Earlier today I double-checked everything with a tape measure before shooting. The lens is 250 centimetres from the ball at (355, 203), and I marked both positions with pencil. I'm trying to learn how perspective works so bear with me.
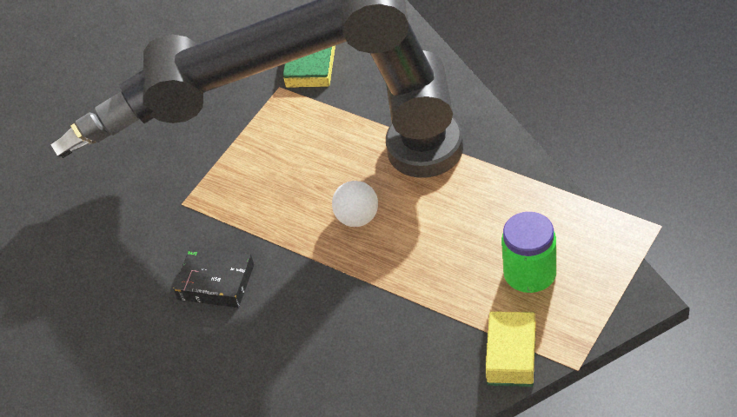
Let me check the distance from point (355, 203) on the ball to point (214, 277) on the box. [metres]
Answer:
0.28 m
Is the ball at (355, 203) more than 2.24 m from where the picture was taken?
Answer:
Yep
